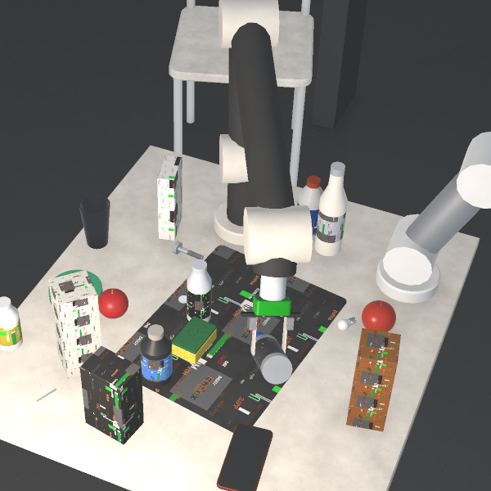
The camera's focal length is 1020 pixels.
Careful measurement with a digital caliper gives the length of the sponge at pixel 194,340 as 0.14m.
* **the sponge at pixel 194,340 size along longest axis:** 0.14m
